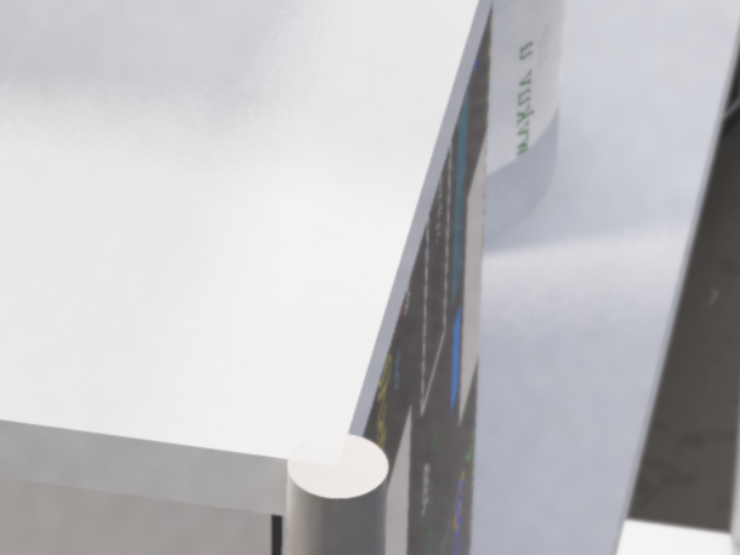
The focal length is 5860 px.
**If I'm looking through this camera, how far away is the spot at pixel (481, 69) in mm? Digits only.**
830

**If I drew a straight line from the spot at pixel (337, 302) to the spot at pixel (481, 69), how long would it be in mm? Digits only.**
207

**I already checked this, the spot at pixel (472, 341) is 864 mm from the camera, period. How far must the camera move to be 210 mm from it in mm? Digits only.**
654

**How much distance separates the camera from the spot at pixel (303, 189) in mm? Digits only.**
642

